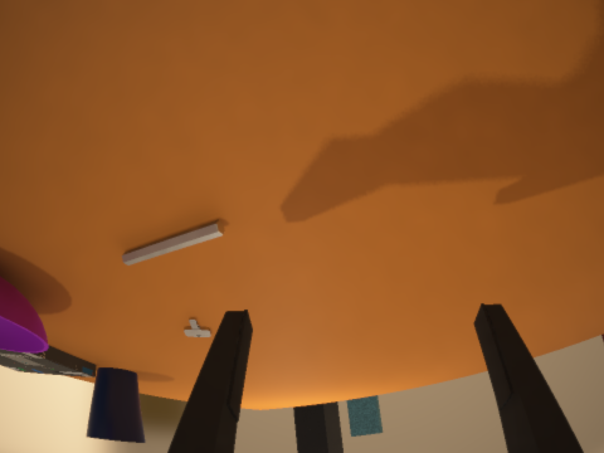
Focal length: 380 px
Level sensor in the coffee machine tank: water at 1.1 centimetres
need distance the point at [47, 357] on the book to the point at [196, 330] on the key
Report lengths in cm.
about 21.4 centimetres
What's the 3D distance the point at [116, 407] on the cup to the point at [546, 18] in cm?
about 52.6 centimetres
